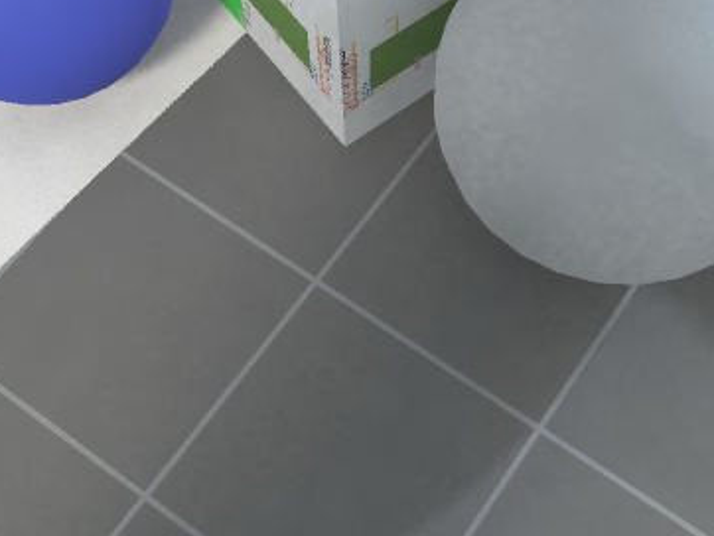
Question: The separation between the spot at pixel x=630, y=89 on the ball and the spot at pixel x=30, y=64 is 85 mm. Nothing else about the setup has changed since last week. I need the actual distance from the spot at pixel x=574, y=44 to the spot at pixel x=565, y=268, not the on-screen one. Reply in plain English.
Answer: 34 mm

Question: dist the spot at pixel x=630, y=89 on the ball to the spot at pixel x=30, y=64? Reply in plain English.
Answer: I get 85 mm.

